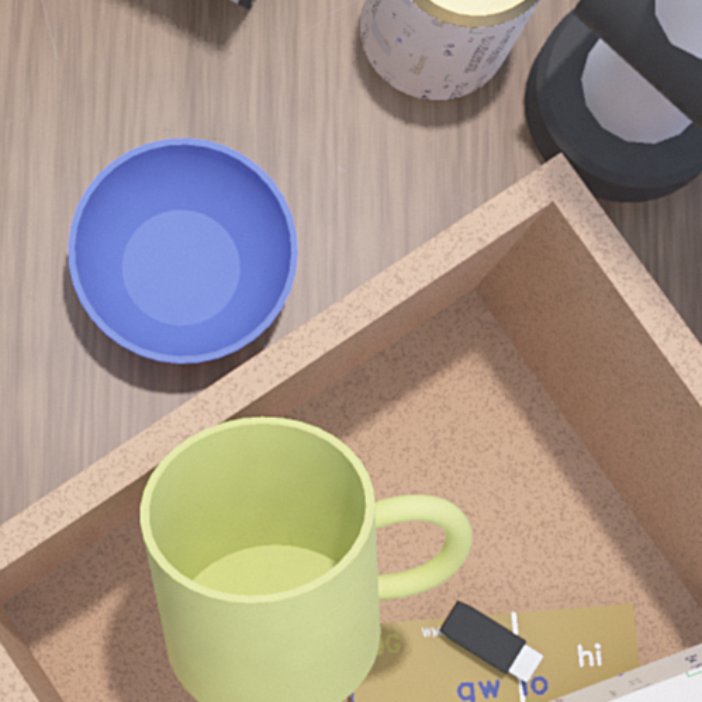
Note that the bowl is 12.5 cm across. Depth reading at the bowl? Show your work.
True span = 12.5 cm (given)
Opposite edges: (103, 329), (262, 170)
Apparent span = √((262 − 103)² + (329 − 170)²) = 225 px
Focal length ≈ 1780 px
Depth = focal length × true span / apparent span = 1780 × 12.5 / 225 = 98.9 cm
